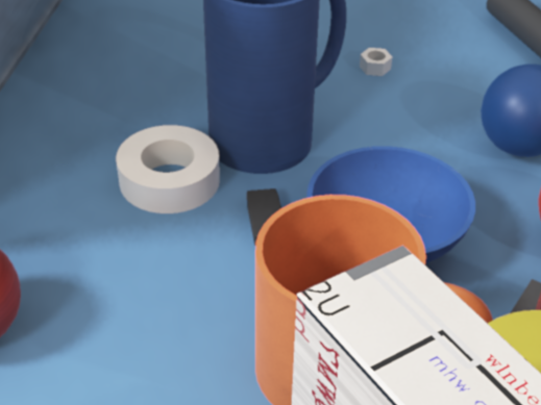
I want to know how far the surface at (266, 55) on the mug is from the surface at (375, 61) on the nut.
About 6 inches.

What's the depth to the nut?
About 25.7 inches.

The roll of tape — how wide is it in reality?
About 2.3 inches.

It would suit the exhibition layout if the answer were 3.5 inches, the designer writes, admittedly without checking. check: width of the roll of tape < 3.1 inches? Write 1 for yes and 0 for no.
1

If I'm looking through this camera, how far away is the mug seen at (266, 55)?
About 20.5 inches.

